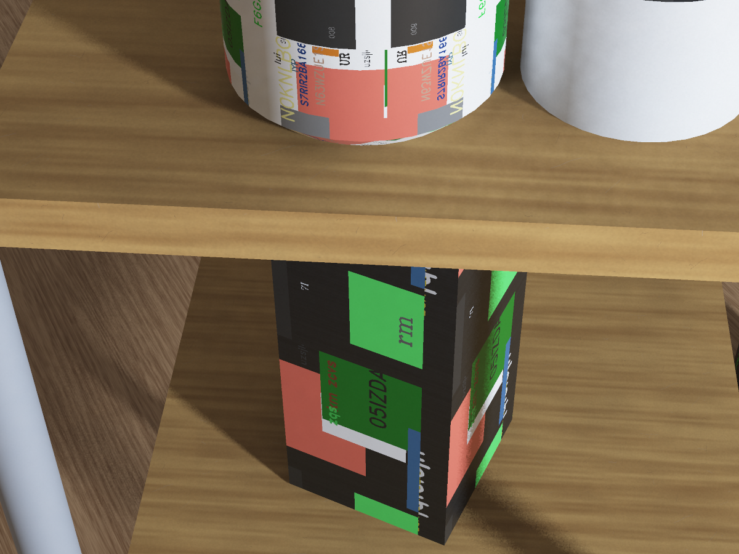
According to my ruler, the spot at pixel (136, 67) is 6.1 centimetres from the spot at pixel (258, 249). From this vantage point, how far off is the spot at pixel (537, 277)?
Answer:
The depth of the spot at pixel (537, 277) is 56.5 centimetres.
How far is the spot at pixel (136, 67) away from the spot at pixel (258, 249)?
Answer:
The straight-line distance between the spot at pixel (136, 67) and the spot at pixel (258, 249) is 6.1 centimetres.
